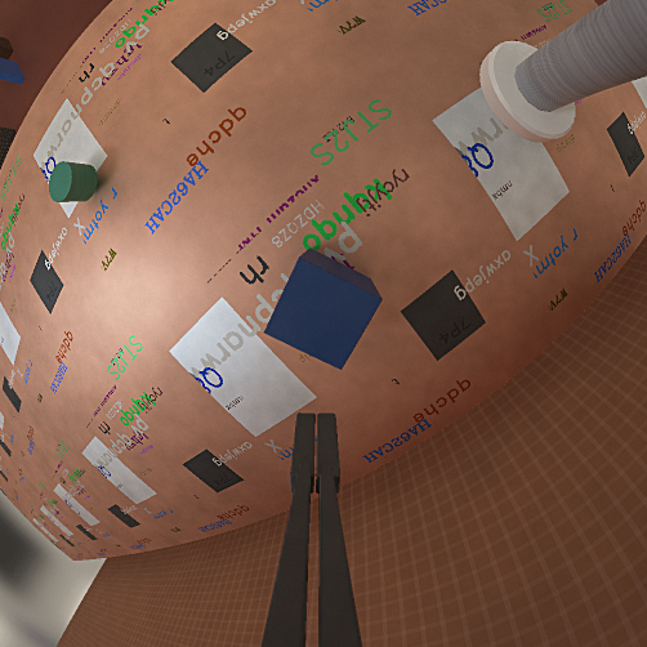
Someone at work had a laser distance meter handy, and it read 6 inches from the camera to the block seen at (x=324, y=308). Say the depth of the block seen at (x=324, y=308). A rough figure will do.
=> 6 inches.
